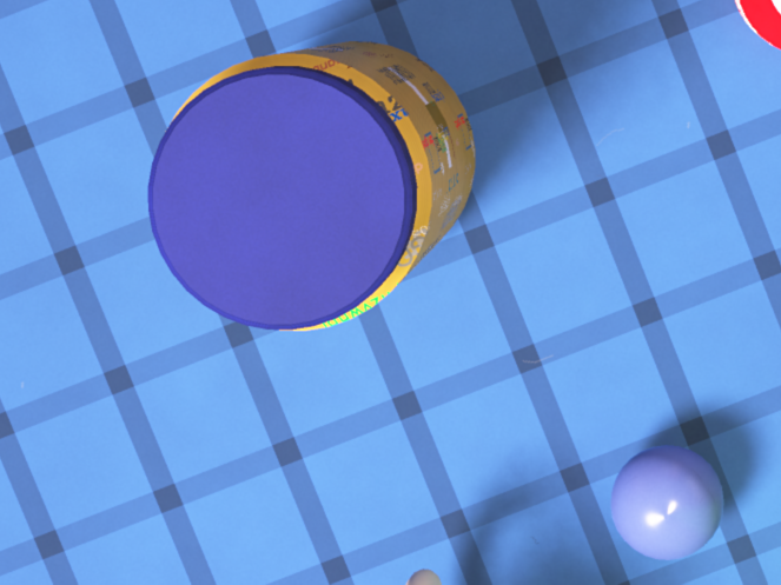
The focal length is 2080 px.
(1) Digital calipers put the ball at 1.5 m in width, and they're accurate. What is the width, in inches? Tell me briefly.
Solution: I think there's been a mix-up: it looks like 1.5 inches, not 1.5 m.
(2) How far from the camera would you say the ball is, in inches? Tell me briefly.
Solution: Close to 28 inches.
